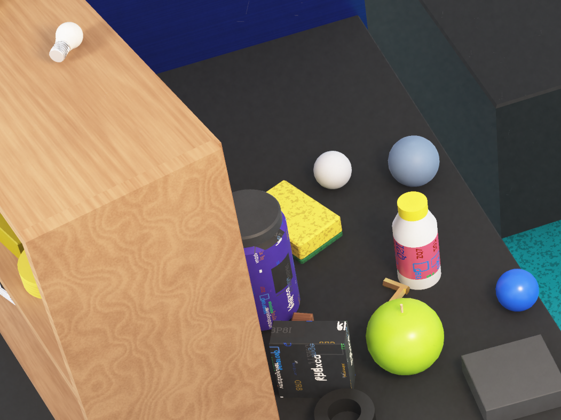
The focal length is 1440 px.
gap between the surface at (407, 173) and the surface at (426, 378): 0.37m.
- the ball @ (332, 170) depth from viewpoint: 2.22m
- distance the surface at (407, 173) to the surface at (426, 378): 0.37m
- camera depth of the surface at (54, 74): 1.69m
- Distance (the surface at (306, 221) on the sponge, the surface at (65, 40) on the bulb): 0.59m
